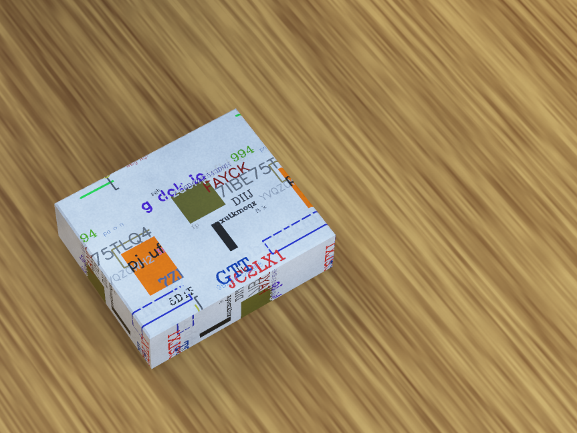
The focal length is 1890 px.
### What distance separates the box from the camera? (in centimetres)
74.2 cm from the camera.

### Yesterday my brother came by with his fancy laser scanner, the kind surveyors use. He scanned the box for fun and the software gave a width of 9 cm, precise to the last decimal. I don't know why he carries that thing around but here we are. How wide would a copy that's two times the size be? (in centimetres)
That comes to 18 cm.

